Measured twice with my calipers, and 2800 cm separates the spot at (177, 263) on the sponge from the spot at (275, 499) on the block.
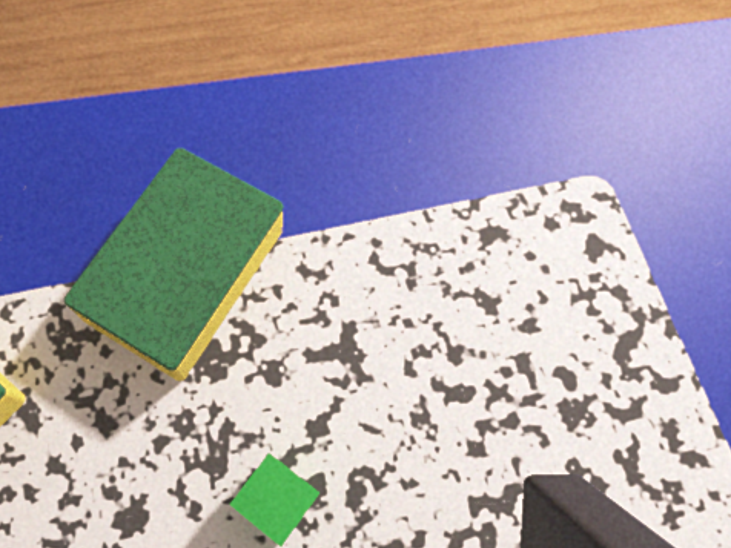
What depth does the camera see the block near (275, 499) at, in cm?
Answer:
27.8 cm
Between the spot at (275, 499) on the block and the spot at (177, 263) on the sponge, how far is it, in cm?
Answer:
That 2800 cm doesn't fit this picture. I'd estimate 12.9 cm.
